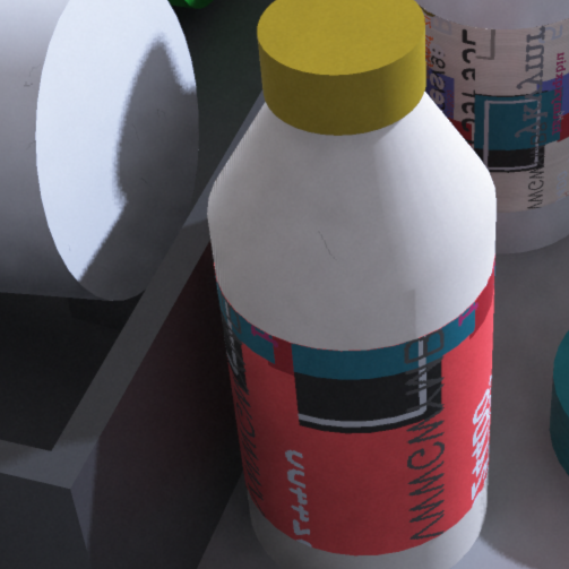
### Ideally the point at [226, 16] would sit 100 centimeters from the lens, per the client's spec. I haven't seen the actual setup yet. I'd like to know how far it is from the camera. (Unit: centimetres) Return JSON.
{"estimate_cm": 51.9}

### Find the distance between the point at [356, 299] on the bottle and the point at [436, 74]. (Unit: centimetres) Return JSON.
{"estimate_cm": 12.7}

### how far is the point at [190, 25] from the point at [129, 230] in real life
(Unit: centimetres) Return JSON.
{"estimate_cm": 15.4}

